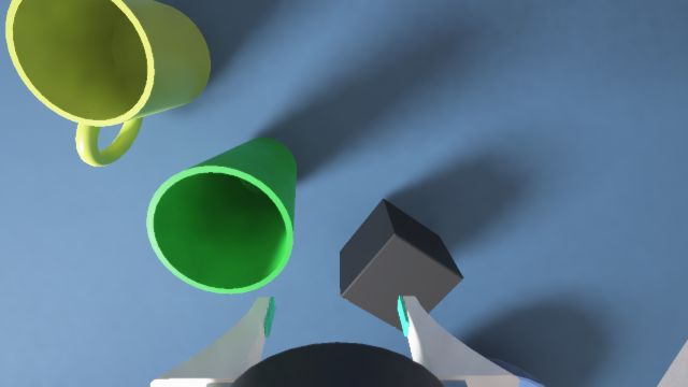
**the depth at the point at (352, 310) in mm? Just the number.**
322

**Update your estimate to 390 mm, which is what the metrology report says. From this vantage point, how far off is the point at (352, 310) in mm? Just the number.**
390

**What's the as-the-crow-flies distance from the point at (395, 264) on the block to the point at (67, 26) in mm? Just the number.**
293

